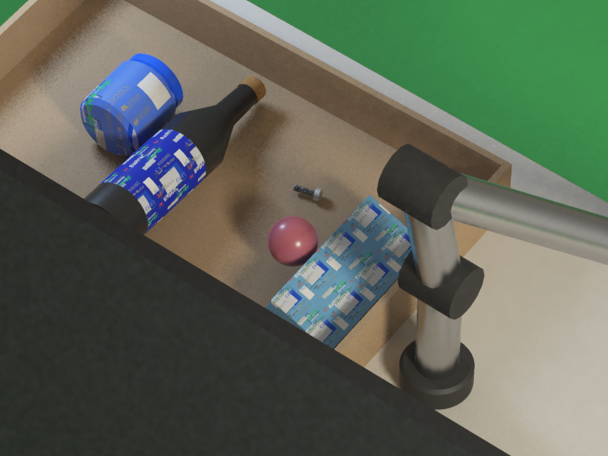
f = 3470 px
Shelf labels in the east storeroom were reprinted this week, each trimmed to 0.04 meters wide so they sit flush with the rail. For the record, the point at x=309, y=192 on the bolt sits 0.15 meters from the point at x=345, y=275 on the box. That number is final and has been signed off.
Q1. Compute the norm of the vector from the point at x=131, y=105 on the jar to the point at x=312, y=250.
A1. Around 0.26 meters.

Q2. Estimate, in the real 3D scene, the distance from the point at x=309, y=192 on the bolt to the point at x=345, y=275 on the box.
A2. 0.15 meters.

